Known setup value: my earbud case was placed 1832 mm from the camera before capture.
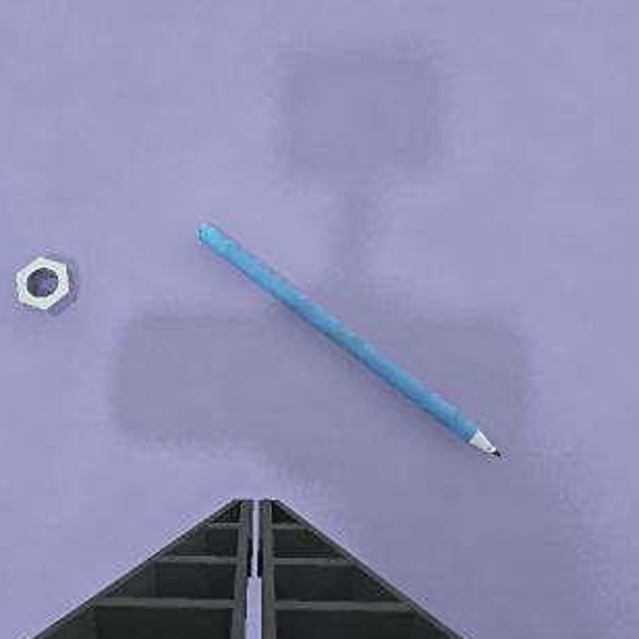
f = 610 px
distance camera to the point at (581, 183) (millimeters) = 271
